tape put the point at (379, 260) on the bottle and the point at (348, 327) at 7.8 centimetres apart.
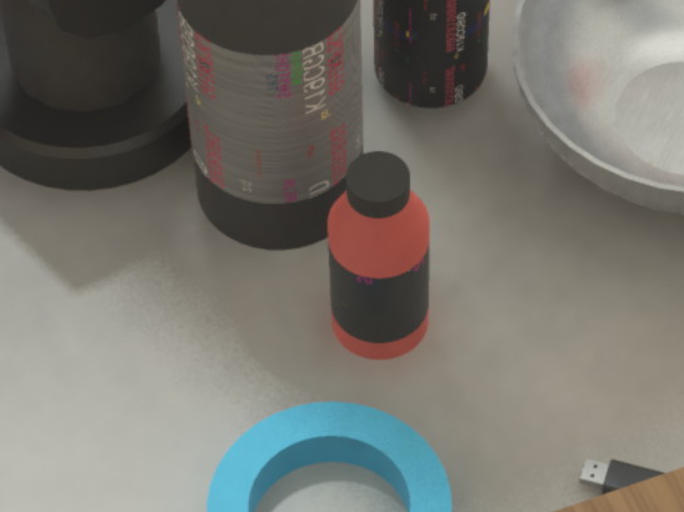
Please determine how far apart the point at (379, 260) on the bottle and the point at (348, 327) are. 7.8 centimetres
